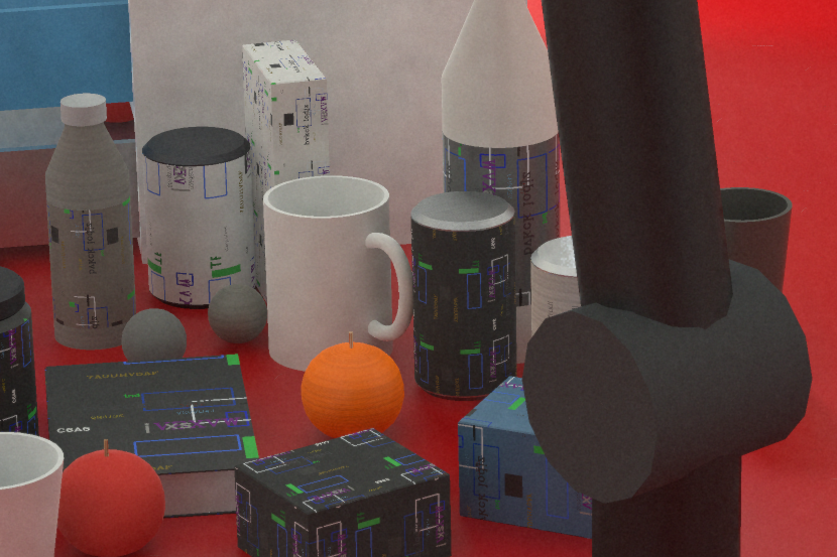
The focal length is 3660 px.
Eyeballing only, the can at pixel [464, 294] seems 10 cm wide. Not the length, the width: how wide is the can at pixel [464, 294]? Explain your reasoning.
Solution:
Depth: about 232.5 cm
Edge pixels: (412, 296), (515, 295)
Size in the image = sqrt((515 - 412)^2 + (296 - 295)^2) = 103 px
Physical size = depth * size in the image / focal length = 232.5 * 103 / 3660 = 6.5 cm
